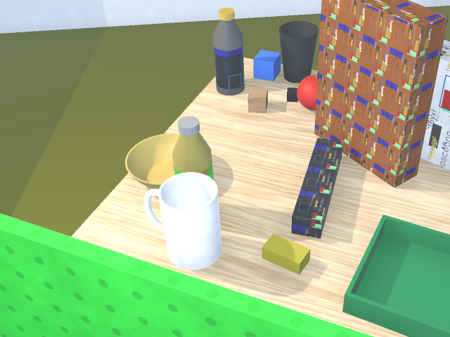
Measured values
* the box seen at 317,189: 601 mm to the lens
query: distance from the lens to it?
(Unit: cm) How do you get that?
Distance = 60.1 cm (from the question)
No estimate is needed, so the answer is 60.1 cm.
